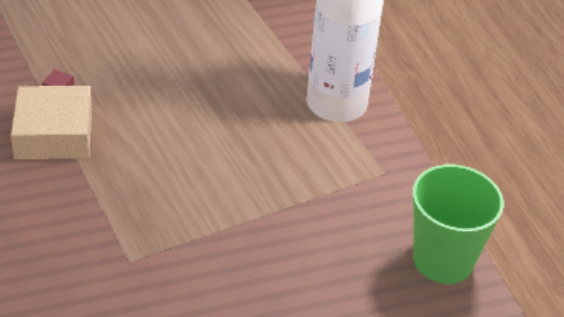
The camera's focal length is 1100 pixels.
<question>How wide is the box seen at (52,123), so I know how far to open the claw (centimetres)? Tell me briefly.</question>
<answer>The span of the box seen at (52,123) from edge to edge is 9cm.</answer>
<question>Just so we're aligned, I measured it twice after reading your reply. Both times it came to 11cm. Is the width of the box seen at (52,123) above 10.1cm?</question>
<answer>yes</answer>
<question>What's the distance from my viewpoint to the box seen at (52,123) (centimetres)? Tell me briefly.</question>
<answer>In camera coordinates, the box seen at (52,123) has a depth of 156.3cm.</answer>
